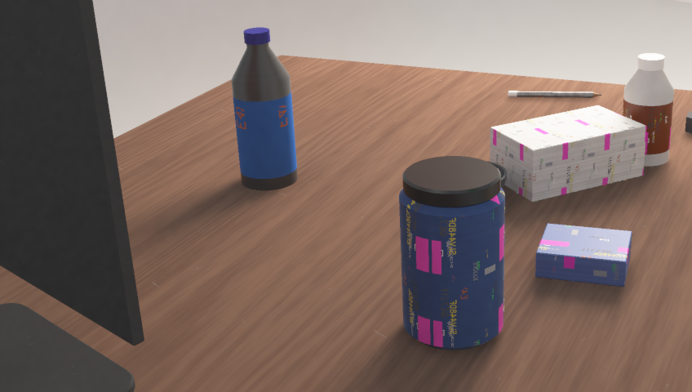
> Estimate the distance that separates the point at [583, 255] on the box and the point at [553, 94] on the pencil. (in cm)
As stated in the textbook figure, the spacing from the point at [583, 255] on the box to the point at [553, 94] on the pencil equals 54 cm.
54
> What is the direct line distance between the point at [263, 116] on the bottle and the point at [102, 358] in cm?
38
